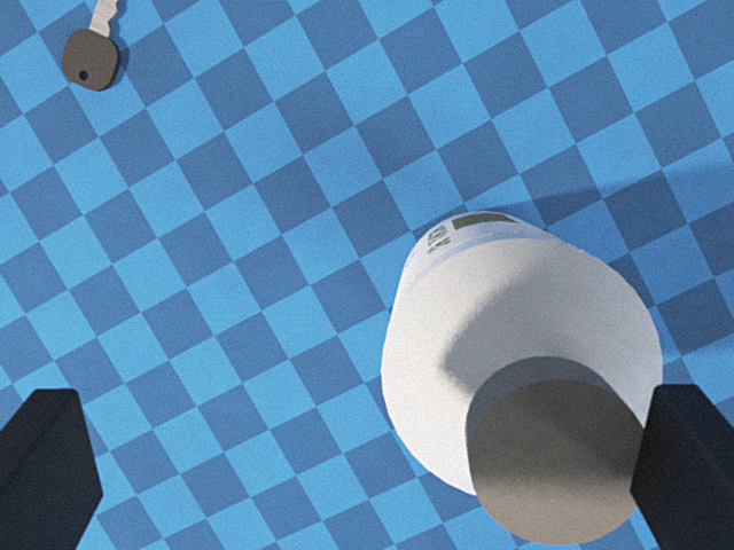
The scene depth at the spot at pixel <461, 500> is 0.267 m.
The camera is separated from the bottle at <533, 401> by 0.101 m.
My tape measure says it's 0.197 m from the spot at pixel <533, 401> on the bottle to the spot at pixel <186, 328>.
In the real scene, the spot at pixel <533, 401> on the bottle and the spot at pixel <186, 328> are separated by 0.197 m, point to point.
